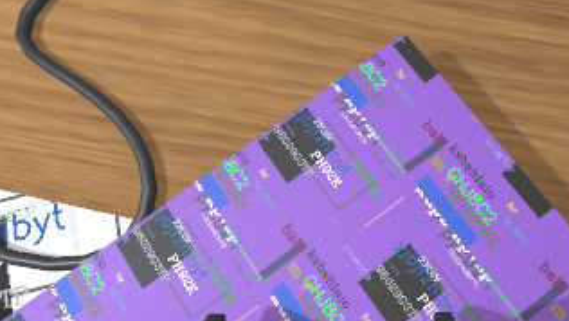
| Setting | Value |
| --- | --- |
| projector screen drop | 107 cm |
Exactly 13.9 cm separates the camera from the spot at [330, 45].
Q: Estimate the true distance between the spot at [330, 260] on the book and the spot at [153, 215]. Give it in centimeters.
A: It comes to 5.1 cm.
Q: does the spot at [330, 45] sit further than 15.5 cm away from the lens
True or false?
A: false
